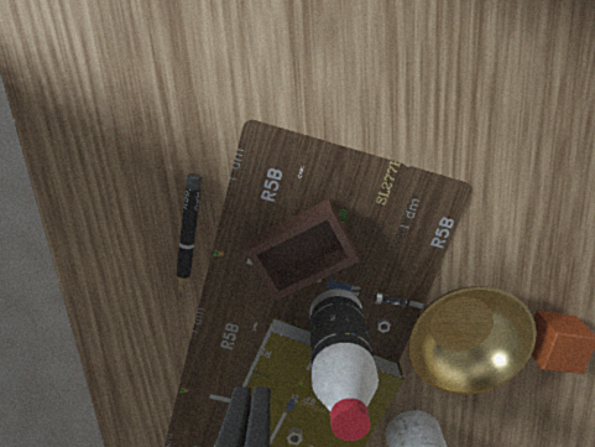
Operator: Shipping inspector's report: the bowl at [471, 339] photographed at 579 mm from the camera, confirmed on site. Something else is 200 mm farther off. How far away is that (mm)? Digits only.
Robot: 779
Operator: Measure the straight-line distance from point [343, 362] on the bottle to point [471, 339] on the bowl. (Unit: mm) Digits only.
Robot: 228
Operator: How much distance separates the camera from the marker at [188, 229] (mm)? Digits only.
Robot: 519
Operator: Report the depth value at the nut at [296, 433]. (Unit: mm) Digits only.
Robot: 584
